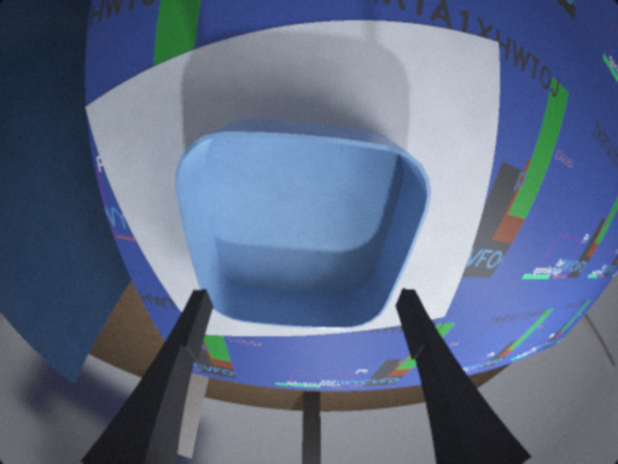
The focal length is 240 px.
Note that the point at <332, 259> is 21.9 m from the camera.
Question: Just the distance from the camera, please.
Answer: 21.9 m can't be right. It looks like about 21.9cm.

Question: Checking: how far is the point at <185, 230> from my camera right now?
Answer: Roughly 14.9cm

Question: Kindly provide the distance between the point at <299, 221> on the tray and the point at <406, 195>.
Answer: Roughly 8.8cm

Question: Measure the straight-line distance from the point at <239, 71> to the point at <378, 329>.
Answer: Roughly 32.3cm

